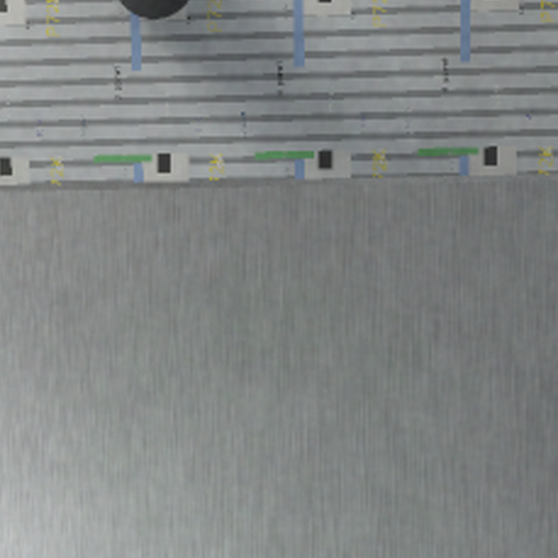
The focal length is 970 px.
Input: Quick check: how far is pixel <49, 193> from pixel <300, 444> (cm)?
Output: The 3D distance between pixel <49, 193> and pixel <300, 444> comes to 9.4 cm.
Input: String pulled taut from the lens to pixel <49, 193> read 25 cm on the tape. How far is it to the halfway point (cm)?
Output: Going by the figure you gave, it's 12.5 cm.
